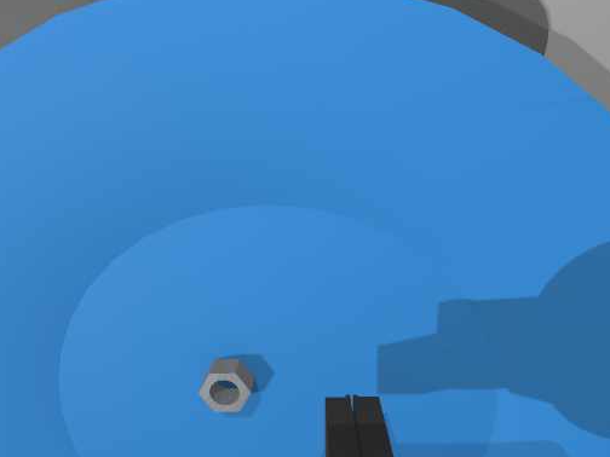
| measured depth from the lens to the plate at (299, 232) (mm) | 105 |
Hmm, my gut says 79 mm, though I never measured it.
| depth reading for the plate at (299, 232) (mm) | 105 |
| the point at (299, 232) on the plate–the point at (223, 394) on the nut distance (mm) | 54 |
